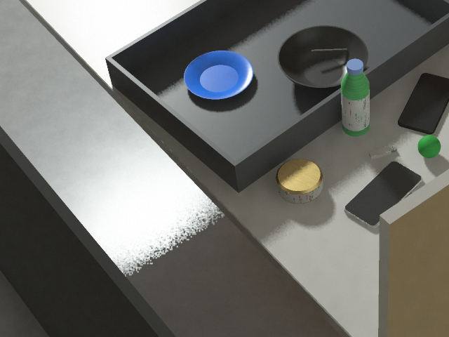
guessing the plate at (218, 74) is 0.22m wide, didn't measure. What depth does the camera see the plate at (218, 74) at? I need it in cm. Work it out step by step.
Actual span ~ 13.9 cm
Edge pixels: (184, 75), (252, 75)
Span in the image = 252 - 184 = 68 px
Focal length ~ 1070 px
Depth = focal length * actual span / span in the image = 1070 * 13.9 / 68 = 218.7 cm
